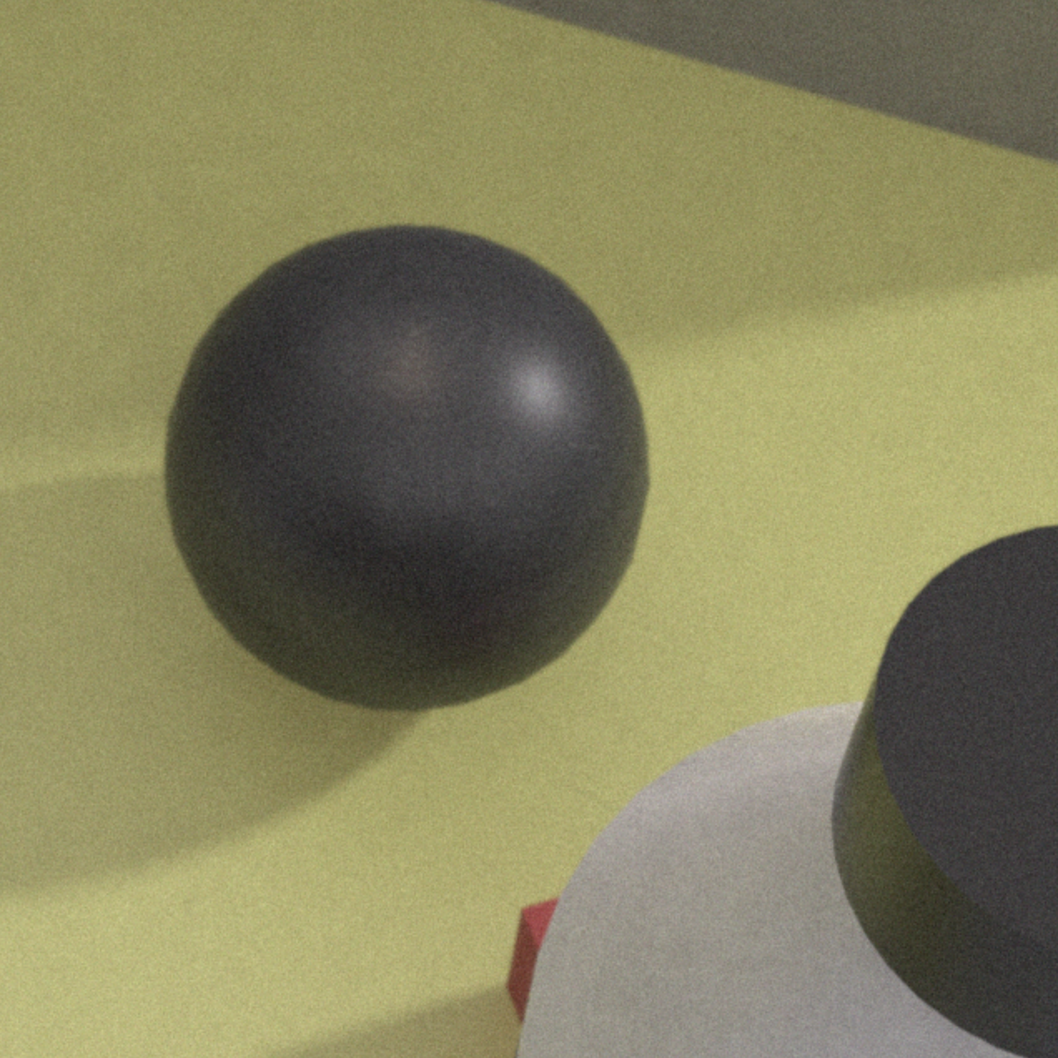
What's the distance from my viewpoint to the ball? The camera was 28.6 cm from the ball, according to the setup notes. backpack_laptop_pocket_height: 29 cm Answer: 28.6 cm.
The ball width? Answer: 5.5 cm.
